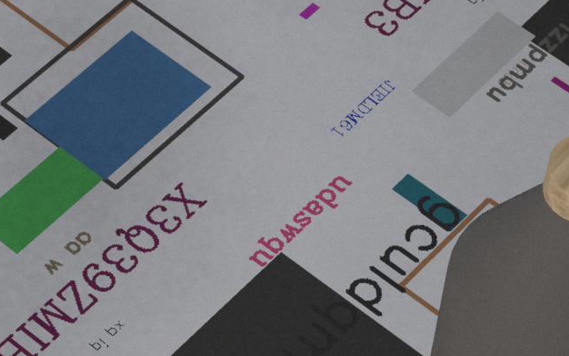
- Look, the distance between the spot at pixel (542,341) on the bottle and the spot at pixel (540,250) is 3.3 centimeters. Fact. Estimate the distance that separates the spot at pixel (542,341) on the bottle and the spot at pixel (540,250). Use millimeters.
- 33 mm
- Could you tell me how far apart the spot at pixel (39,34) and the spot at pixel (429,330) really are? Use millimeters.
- 243 mm
